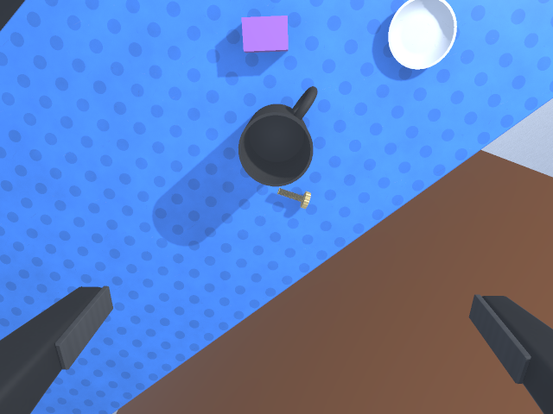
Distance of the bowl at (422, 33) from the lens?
42.9cm
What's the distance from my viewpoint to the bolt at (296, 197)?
49.2cm
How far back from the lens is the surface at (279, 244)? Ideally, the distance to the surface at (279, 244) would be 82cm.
53.4cm
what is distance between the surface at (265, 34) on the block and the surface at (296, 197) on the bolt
20.7cm
